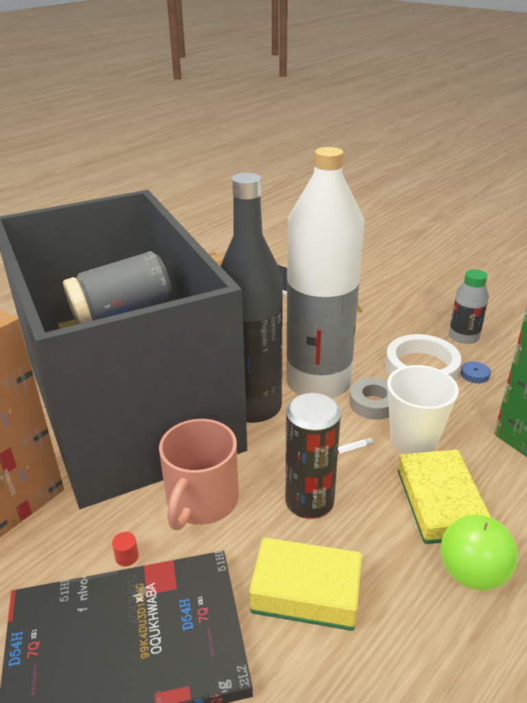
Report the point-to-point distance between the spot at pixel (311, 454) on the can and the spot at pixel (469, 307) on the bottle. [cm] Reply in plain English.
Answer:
That's roughly 40.8 cm.
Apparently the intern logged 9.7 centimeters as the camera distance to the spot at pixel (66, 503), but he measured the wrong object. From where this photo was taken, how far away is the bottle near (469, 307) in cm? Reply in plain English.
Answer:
Maybe 91.2 cm.
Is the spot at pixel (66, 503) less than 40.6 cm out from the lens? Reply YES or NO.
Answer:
NO.
